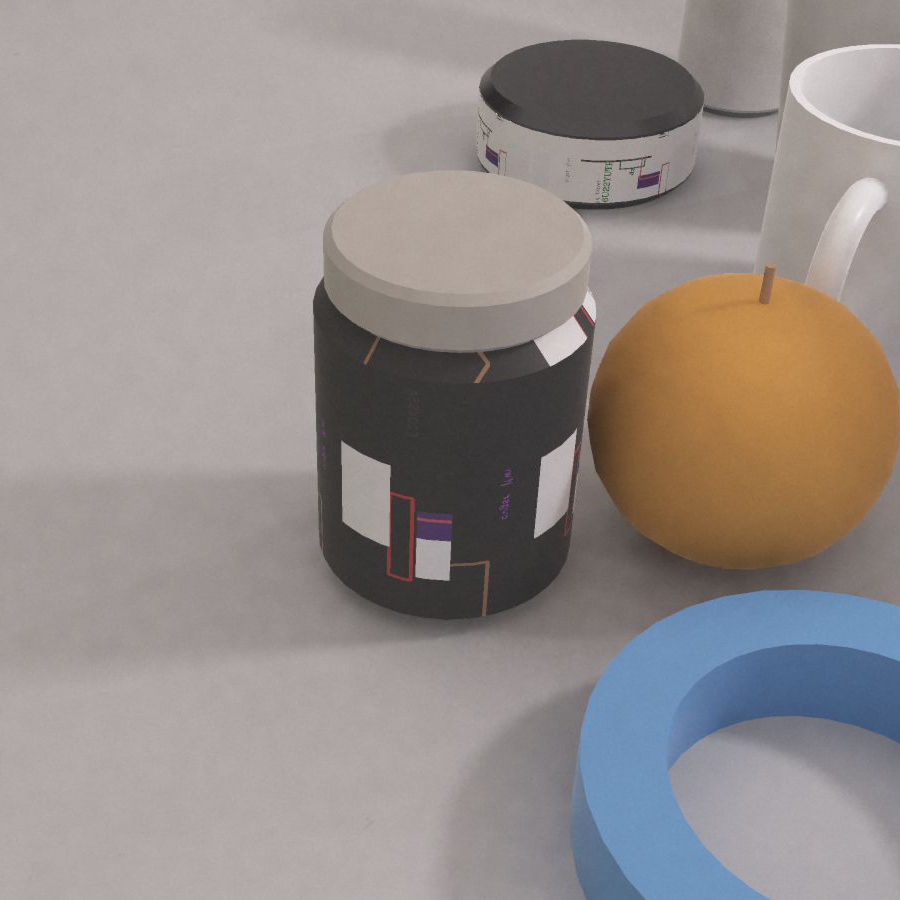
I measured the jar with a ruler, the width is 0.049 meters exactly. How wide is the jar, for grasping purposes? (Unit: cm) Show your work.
Real size = 4.9 cm (given)
There's nothing to calculate: the width is 4.9 cm.
